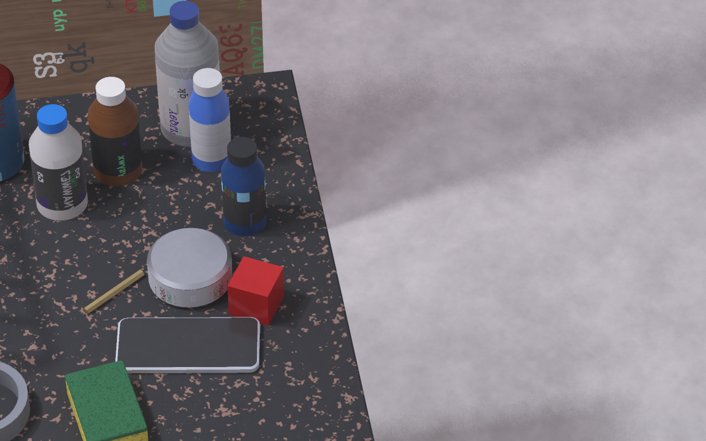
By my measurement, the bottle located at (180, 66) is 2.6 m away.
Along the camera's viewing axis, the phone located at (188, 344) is 2.48 m out.
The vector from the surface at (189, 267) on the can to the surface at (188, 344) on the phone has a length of 0.08 m.
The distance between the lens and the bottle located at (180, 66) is 2.6 m.
